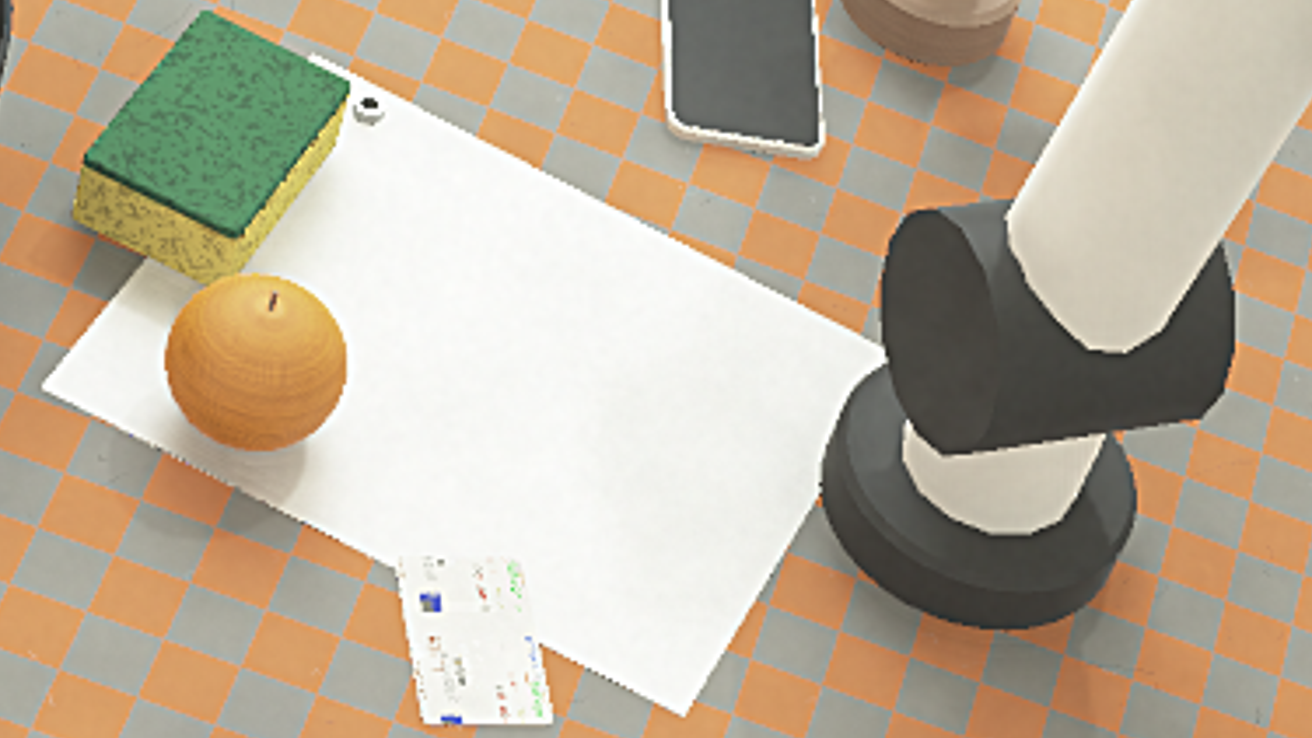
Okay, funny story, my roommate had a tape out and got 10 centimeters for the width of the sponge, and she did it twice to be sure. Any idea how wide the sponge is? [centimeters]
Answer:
10 centimeters
